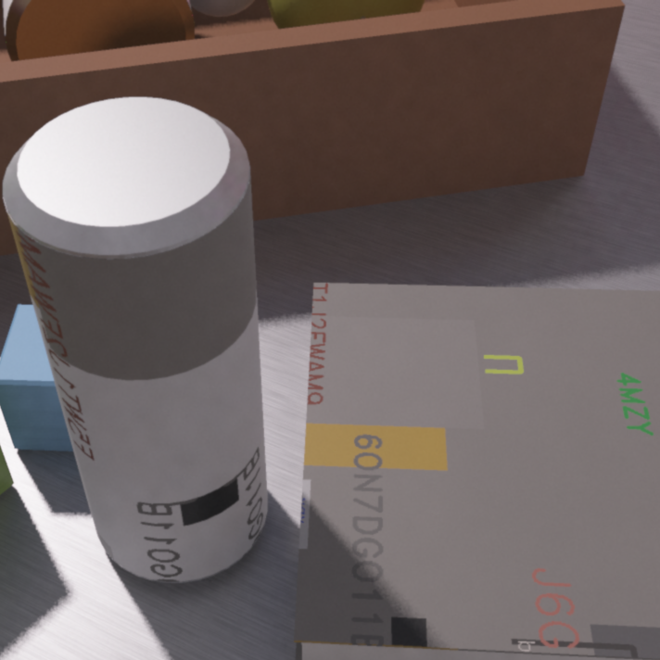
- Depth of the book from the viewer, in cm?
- 29.5 cm
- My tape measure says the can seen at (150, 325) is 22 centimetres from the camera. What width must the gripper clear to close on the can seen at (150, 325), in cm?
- 5 cm
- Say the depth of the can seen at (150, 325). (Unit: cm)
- 22 cm
